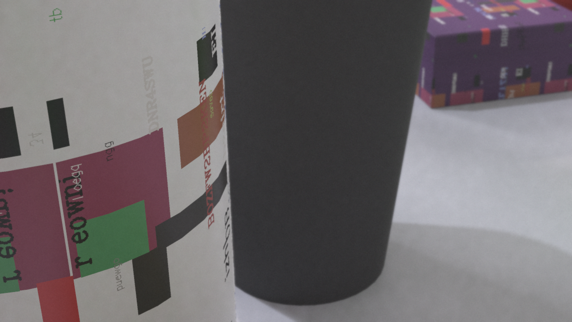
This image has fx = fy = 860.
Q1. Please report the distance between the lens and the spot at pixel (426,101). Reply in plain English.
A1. Measured from the camera, the spot at pixel (426,101) is 432 millimeters away.

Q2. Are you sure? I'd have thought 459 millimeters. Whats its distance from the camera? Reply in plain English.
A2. The distance between the lens and the spot at pixel (426,101) is 432 millimeters.

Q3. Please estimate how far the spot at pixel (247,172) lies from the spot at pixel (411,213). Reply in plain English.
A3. The straight-line distance between the spot at pixel (247,172) and the spot at pixel (411,213) is 100 millimeters.

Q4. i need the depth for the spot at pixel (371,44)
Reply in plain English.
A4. The distance from the camera to the spot at pixel (371,44) is 238 millimeters.

